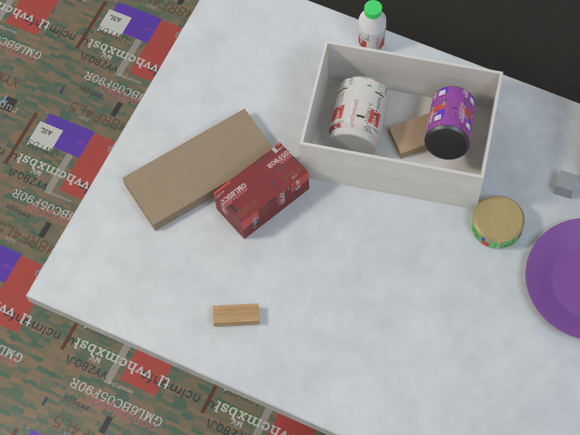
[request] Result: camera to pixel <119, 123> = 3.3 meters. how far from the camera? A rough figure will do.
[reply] 3.3 meters.
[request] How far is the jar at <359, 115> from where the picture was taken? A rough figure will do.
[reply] Around 2.2 meters.
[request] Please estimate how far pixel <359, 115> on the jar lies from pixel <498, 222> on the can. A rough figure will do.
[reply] Around 0.3 meters.
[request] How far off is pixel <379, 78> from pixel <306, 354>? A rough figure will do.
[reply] Around 0.5 meters.
